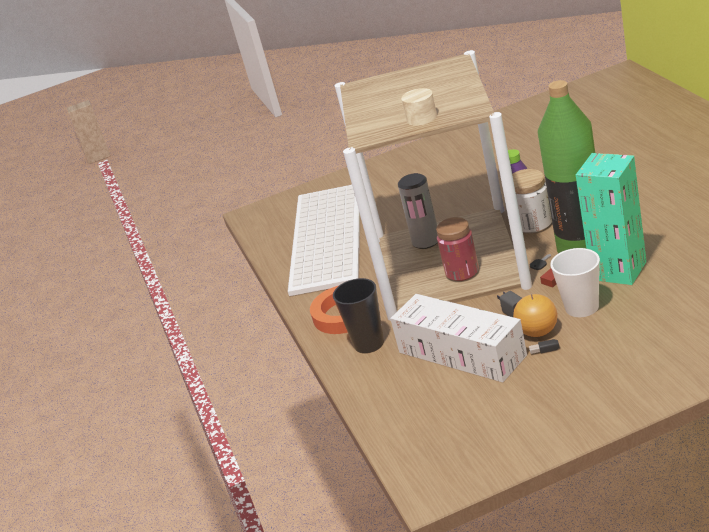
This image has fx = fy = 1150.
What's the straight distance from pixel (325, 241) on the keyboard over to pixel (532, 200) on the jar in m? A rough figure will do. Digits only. 0.4
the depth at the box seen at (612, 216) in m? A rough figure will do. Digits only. 1.8
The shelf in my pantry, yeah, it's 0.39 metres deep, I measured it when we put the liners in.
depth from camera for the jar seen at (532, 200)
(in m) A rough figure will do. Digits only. 2
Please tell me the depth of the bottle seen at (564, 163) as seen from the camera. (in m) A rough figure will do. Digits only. 1.9
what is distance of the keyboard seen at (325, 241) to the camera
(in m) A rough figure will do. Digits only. 2.2
